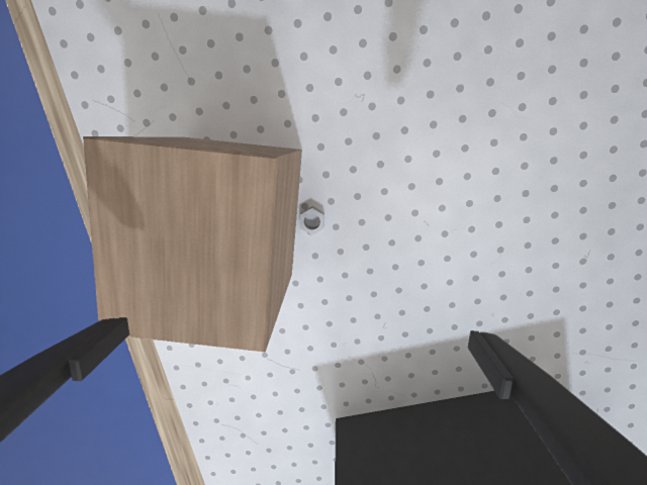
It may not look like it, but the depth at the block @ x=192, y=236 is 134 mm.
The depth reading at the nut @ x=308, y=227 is 217 mm.
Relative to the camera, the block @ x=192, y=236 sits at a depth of 134 mm.
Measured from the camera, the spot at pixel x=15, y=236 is 1211 mm away.
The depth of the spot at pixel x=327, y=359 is 247 mm.
